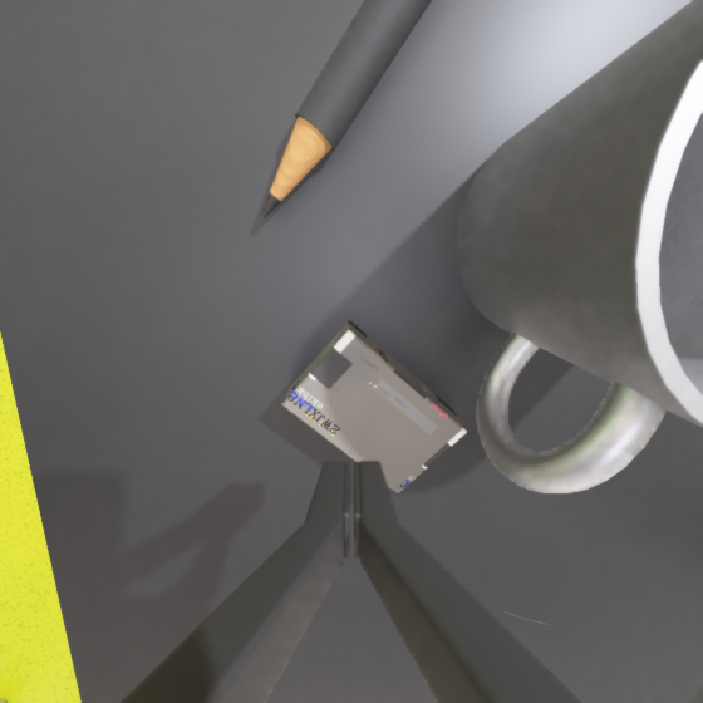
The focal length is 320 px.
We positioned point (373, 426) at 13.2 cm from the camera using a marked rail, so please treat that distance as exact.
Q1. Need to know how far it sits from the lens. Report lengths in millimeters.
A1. 132 mm

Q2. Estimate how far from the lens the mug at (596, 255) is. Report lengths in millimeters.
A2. 56 mm

